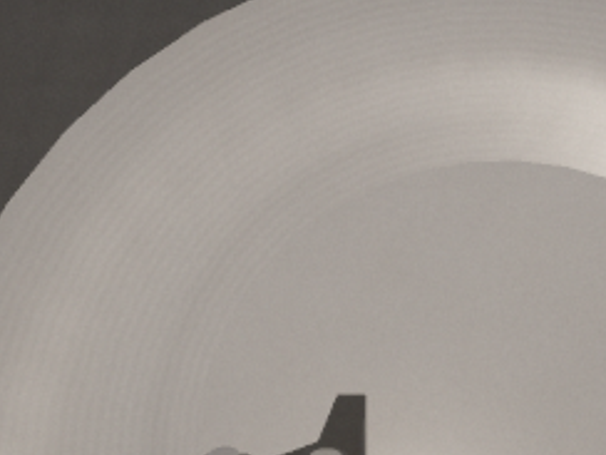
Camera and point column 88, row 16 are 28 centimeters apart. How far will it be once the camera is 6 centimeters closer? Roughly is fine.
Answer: 22 centimeters
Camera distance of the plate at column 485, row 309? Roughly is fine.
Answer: 21 centimeters
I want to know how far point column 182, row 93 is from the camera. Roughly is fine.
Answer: 23 centimeters
